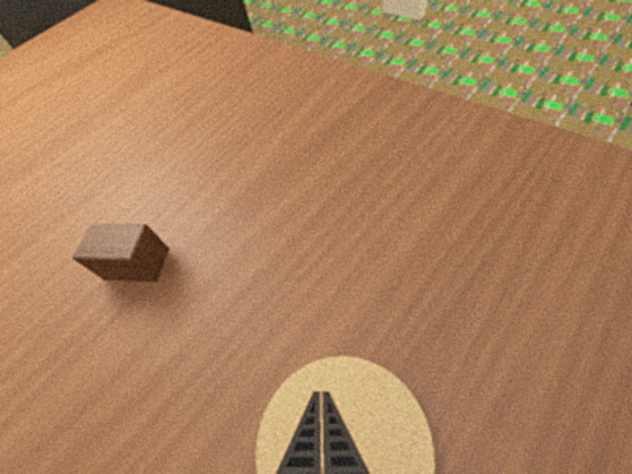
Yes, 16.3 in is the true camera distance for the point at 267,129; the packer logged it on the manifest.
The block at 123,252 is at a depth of 11.5 in.
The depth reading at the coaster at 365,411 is 9.3 in.
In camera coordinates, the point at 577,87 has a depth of 64 in.
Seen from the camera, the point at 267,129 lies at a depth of 16.3 in.
